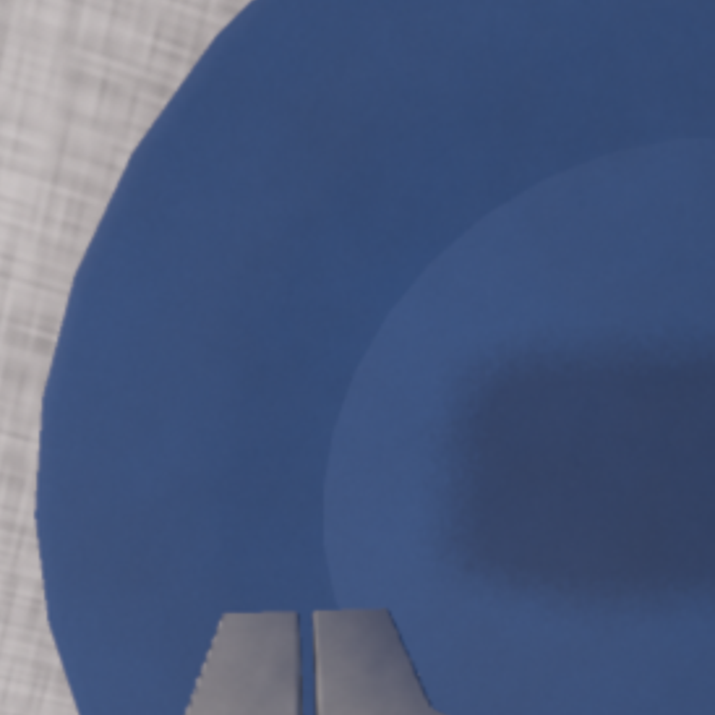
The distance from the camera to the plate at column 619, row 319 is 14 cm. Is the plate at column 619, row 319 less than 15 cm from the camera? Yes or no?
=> yes
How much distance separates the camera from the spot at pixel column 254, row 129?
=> approximately 11.8 cm
